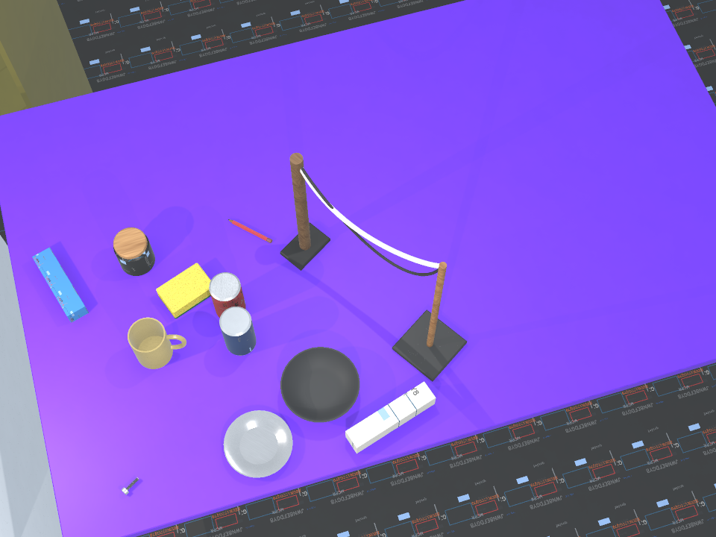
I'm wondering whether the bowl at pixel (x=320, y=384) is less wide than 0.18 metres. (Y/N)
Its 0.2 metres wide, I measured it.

N

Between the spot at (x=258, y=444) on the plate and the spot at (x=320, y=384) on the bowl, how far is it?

0.22 metres

